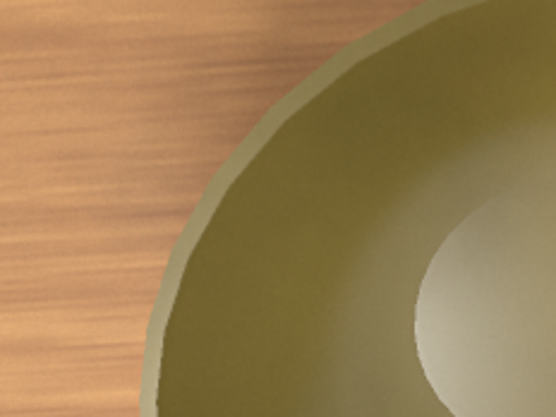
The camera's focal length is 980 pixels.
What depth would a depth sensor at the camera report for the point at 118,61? 212 mm
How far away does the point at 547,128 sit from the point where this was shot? 199 mm
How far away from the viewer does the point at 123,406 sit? 241 mm
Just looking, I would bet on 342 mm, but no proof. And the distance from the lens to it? 241 mm
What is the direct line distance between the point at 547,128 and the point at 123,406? 121 mm
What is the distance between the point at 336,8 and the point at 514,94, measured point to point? 41 mm
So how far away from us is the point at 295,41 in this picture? 206 mm
